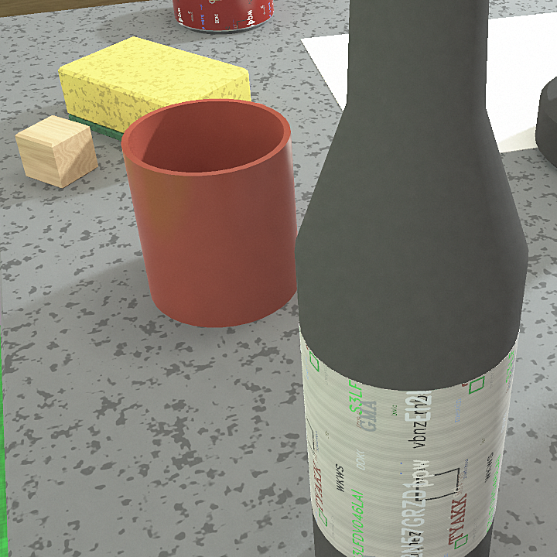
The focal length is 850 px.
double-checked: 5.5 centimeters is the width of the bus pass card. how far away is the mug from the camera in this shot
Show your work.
Physical size ≈ 7.2 cm
Edge pixels: (138, 227), (294, 197)
Size in pixels = sqrt((294 - 138)^2 + (227 - 197)^2) = 159 px
Depth = focal length * physical size / size in pixels = 850 * 7.2 / 159 = 38.5 cm
